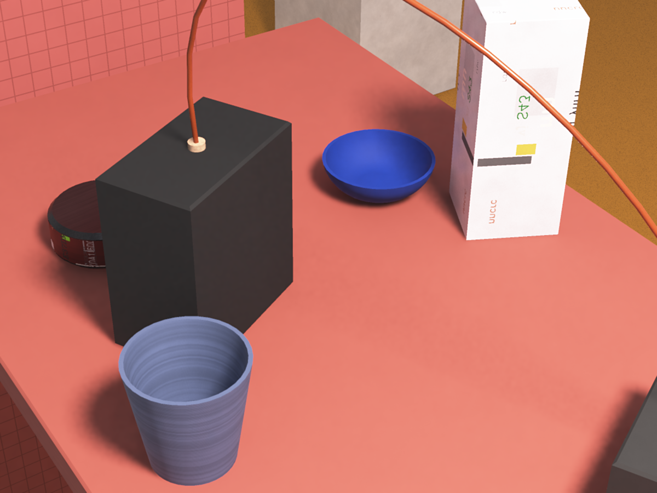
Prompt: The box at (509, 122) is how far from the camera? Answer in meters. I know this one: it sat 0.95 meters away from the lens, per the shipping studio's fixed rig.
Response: 0.95 meters

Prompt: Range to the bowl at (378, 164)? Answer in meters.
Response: 1.1 meters

